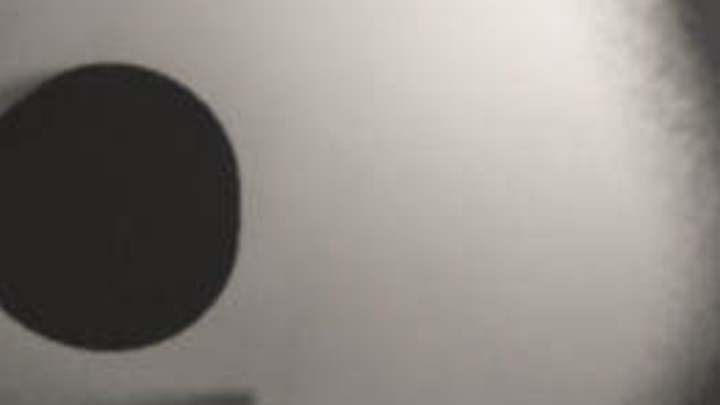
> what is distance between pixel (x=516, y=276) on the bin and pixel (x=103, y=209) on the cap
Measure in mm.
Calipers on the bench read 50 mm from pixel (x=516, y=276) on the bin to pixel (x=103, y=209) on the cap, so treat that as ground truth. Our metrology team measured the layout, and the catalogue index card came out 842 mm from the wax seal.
50
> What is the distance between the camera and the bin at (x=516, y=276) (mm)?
99
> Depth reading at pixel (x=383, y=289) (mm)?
98
